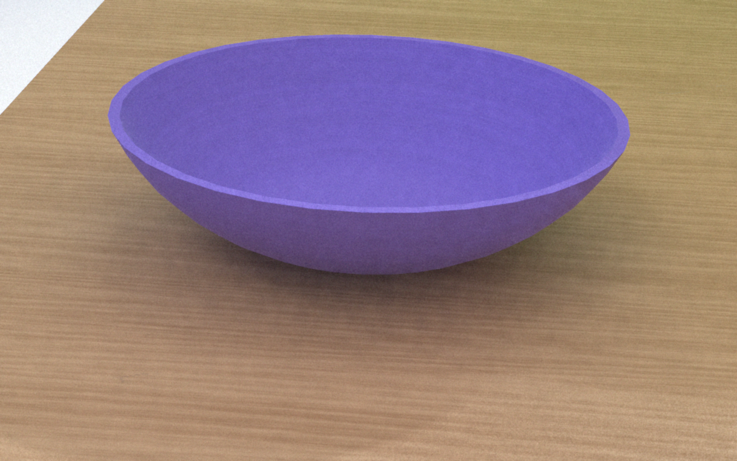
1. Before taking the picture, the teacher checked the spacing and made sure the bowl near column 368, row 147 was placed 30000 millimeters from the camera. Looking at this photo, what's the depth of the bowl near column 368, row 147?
It looks closer to 442 millimeters, so I'd double-check that 30000 millimeters.
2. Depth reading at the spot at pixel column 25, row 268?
375 millimeters
